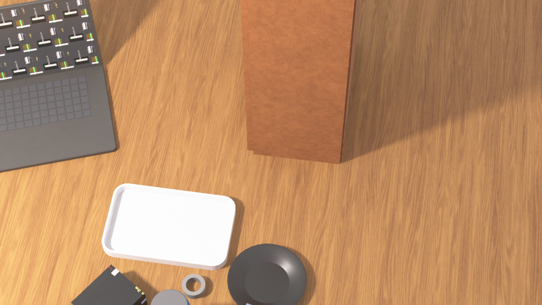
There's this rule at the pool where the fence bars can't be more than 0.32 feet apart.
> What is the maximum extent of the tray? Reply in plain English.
It's 0.9 feet long.
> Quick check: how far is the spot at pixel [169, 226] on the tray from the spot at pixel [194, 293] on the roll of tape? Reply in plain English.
About 0.6 feet.
